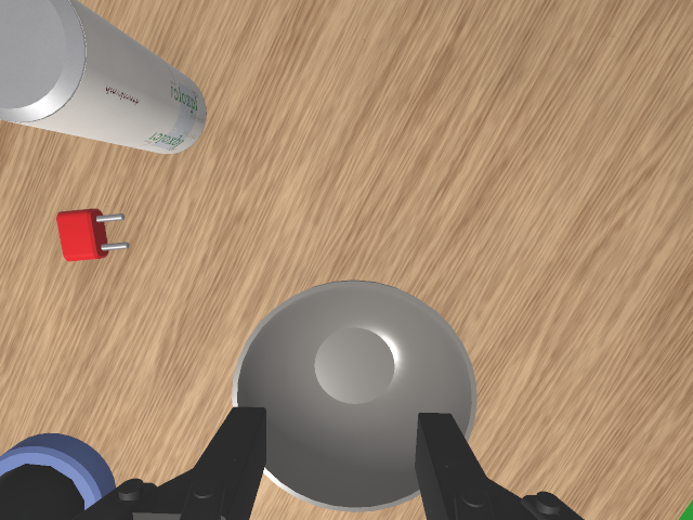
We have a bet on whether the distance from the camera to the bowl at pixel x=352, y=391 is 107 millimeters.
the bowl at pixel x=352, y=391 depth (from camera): 306 millimeters.
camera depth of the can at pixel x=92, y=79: 164 millimeters.
